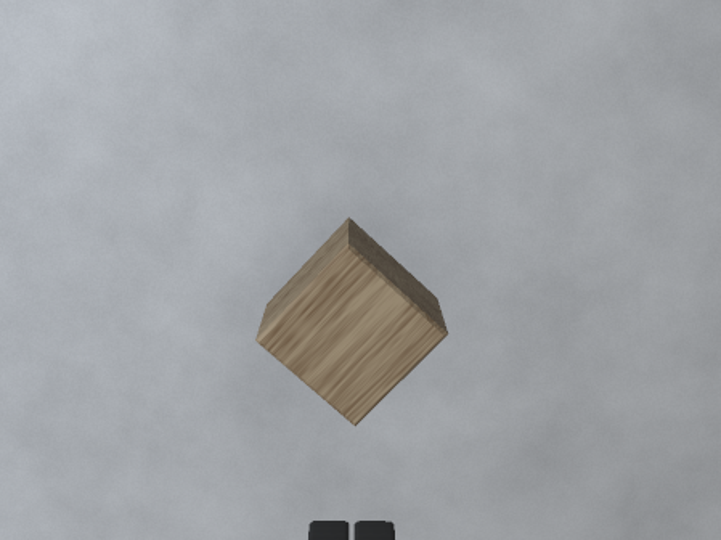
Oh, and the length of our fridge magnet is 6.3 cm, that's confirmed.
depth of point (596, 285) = 34.9 cm
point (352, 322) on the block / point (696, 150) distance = 14.1 cm
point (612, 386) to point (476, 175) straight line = 9.9 cm
